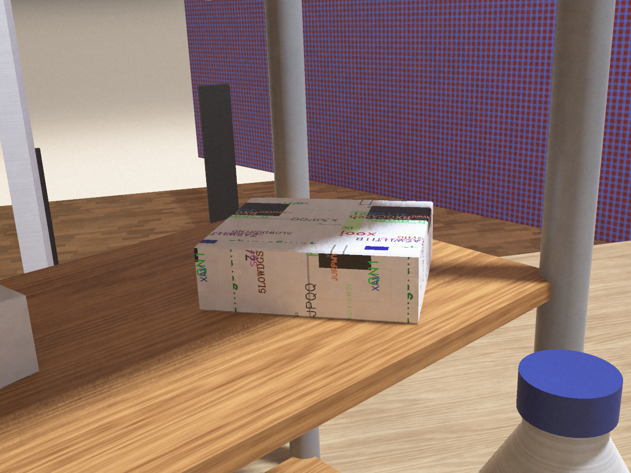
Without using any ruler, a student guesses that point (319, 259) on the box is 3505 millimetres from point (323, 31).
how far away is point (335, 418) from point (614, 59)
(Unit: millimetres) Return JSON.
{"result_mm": 3142}
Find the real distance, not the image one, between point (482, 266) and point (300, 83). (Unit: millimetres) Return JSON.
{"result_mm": 160}
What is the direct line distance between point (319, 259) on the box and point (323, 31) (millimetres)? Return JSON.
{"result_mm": 4390}
